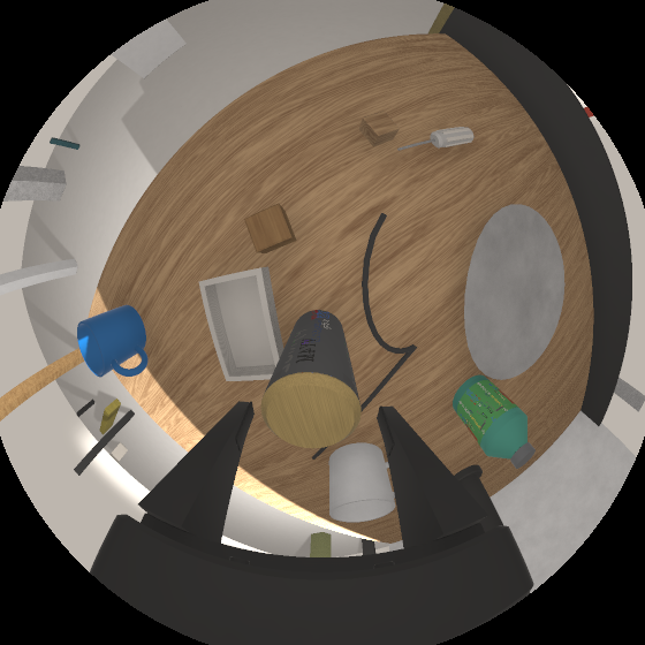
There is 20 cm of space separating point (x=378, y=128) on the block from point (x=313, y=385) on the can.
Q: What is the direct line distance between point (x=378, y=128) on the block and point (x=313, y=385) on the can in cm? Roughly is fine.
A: 20 cm.
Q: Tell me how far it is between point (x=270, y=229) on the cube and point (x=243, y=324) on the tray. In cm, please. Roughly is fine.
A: 9 cm.
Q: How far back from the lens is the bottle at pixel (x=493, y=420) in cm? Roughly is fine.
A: 15 cm.
